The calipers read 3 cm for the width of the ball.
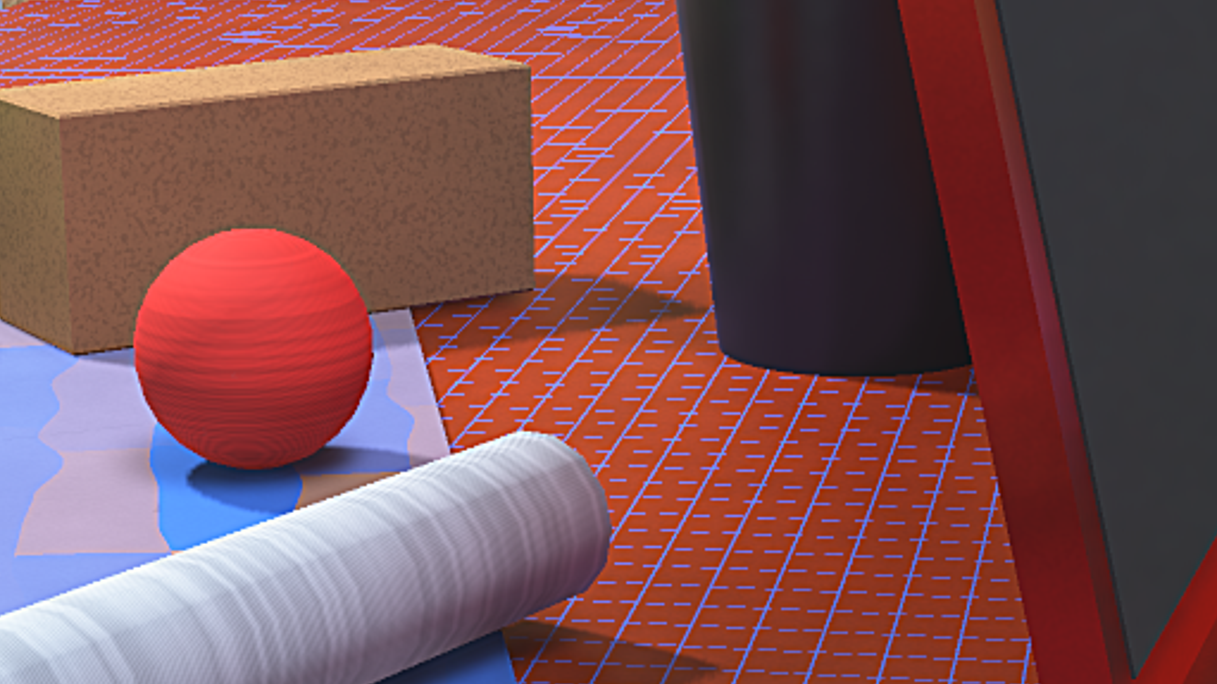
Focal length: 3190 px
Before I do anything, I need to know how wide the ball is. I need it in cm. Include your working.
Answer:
Real span = 3.0 cm (from the question)
So the width is 3.0 cm.
